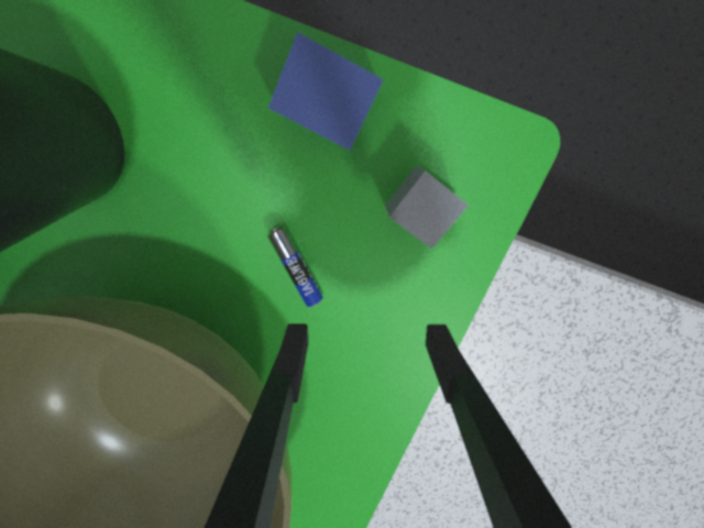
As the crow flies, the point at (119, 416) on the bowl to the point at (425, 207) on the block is 224mm.
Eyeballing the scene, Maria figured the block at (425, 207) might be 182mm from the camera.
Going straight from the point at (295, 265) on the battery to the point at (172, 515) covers 176mm.
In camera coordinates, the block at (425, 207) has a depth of 167mm.
